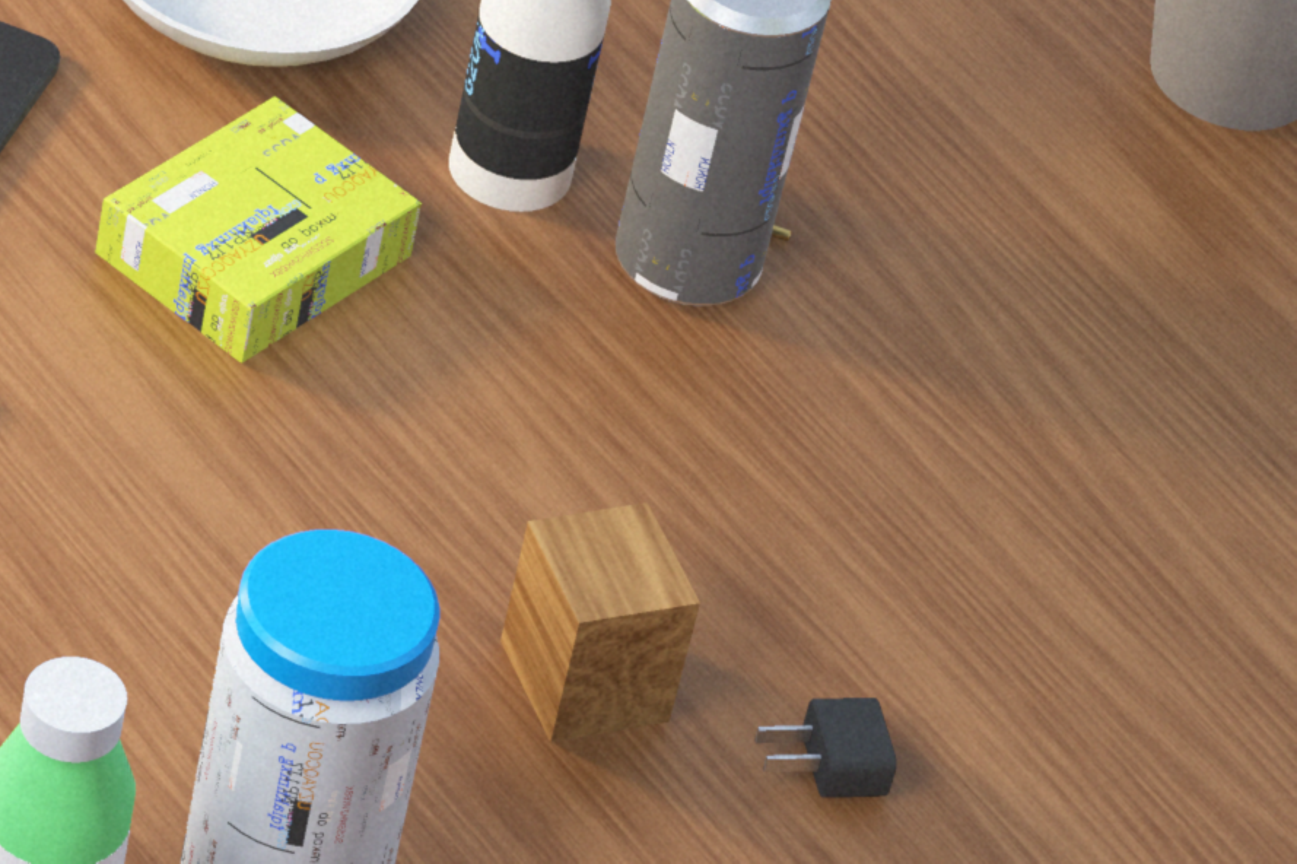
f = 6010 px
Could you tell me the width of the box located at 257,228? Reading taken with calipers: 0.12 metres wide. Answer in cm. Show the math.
Real size = 12.0 cm (as stated)
So the width is 12.0 cm.
